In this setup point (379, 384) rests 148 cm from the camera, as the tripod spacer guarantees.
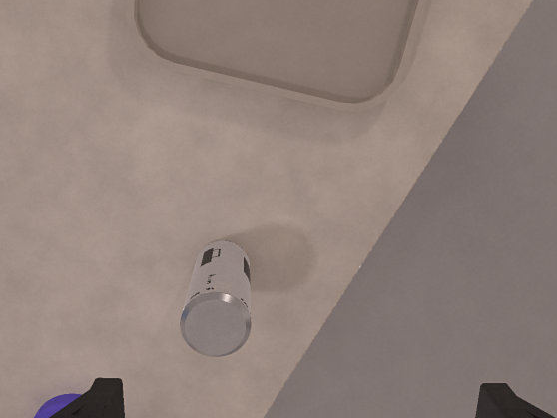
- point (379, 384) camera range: 148 cm
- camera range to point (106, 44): 44 cm
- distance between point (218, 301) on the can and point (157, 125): 19 cm
